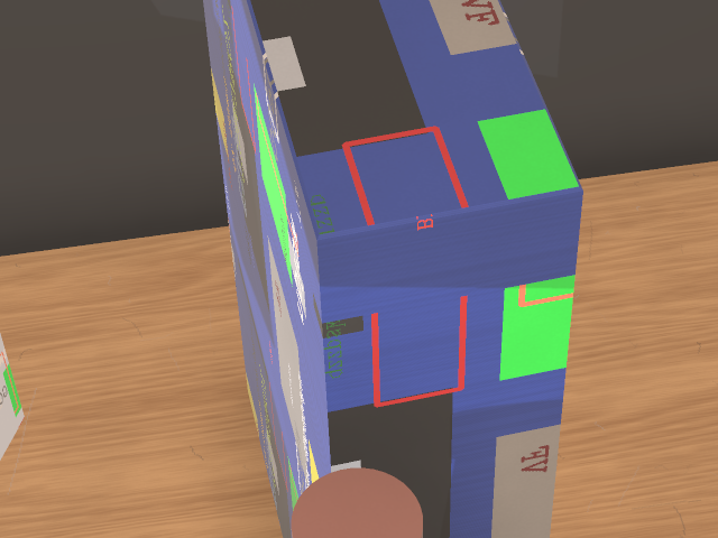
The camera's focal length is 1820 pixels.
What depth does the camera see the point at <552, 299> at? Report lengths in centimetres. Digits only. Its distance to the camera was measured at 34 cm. 34
